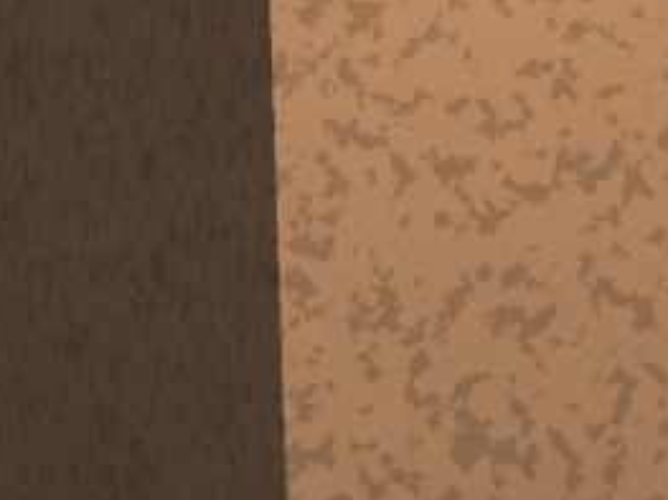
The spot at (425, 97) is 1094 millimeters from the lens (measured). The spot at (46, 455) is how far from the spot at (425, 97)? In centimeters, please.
10.4 cm
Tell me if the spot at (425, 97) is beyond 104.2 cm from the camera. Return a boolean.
true
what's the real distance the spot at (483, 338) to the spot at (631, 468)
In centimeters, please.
2.5 cm
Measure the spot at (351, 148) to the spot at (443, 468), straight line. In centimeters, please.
4 cm
